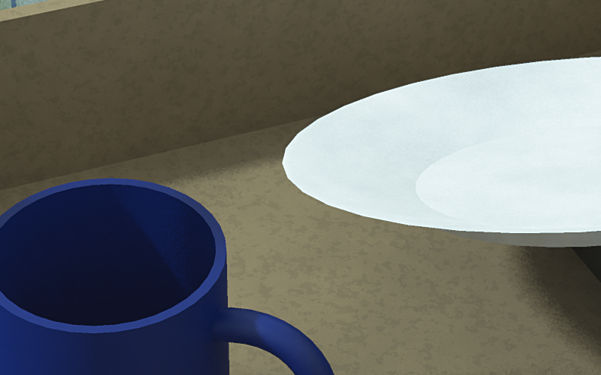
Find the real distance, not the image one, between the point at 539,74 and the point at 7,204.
Roughly 20cm in a straight line.

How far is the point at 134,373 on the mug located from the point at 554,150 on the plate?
~18.4cm

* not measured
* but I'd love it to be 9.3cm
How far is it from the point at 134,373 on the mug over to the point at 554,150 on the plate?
It's about 18.4cm.

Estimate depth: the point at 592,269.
69.2cm.

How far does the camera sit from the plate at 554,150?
Somewhere near 65.7cm.

